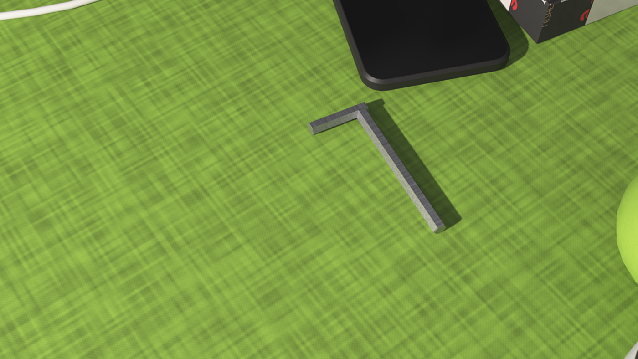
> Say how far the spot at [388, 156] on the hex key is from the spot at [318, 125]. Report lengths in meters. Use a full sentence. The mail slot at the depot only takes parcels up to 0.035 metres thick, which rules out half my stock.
The vector from the spot at [388, 156] on the hex key to the spot at [318, 125] has a length of 0.036 metres.
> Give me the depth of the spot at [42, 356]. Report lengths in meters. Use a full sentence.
The camera sees the spot at [42, 356] at a depth of 0.322 metres.
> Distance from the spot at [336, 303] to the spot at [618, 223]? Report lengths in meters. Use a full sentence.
As the crow flies, the spot at [618, 223] to the spot at [336, 303] is 0.116 metres.
